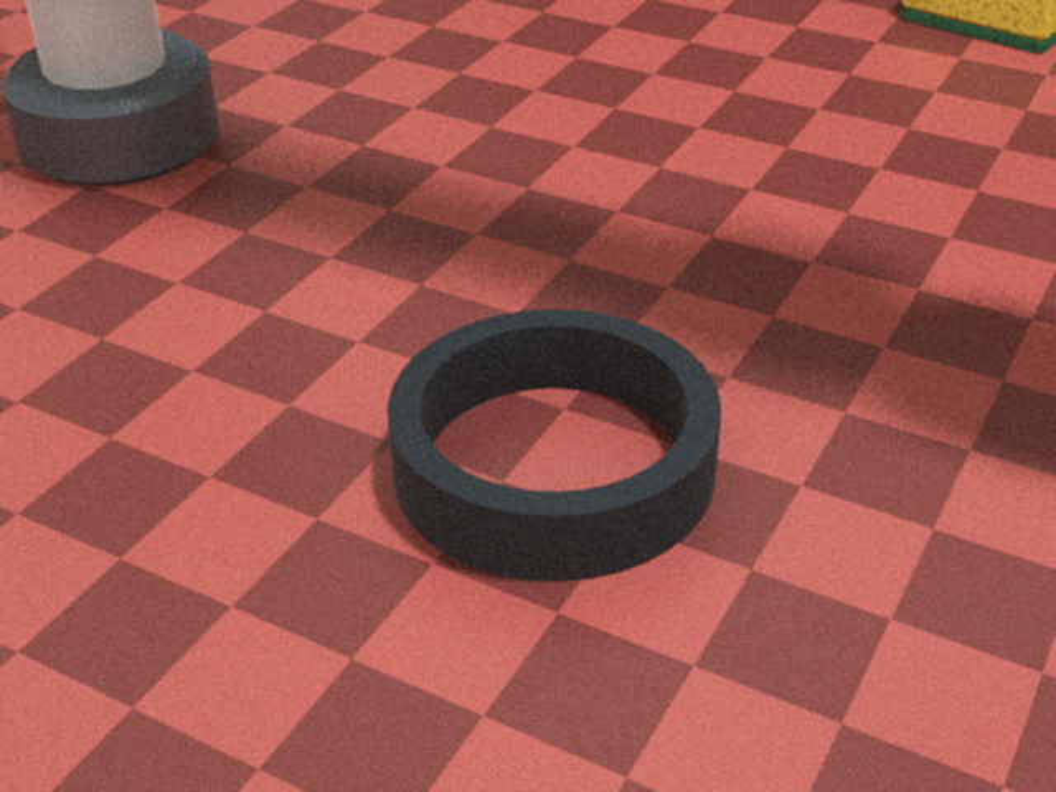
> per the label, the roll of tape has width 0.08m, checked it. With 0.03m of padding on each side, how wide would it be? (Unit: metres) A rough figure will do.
0.14m
